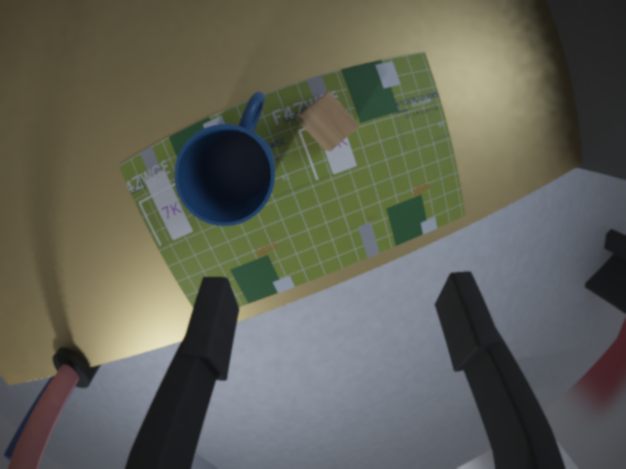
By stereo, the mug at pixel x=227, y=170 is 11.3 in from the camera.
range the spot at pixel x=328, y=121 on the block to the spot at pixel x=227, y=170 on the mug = 4.7 in
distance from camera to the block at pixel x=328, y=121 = 10.1 in
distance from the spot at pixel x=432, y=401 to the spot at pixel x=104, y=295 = 84.8 in
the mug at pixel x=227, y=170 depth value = 11.3 in
